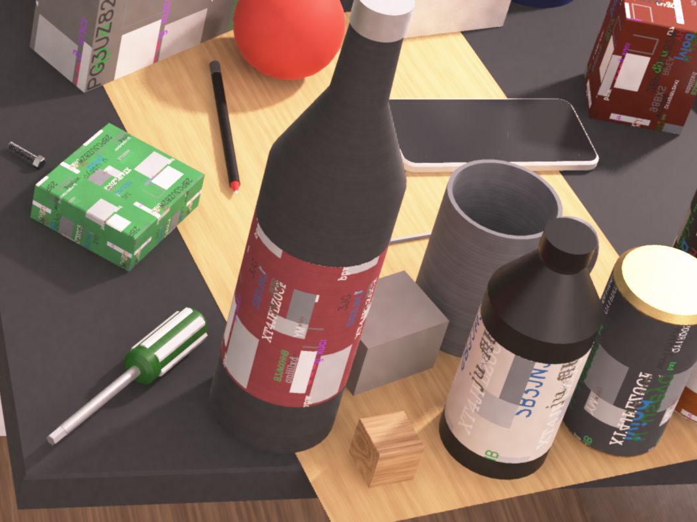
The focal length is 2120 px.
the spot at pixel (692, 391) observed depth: 1.31 meters
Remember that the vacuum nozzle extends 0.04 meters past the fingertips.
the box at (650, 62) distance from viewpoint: 1.5 meters
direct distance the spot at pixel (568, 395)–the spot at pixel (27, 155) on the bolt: 0.39 meters
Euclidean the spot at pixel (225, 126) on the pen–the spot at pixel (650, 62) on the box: 0.31 meters
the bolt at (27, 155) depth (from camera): 1.37 meters
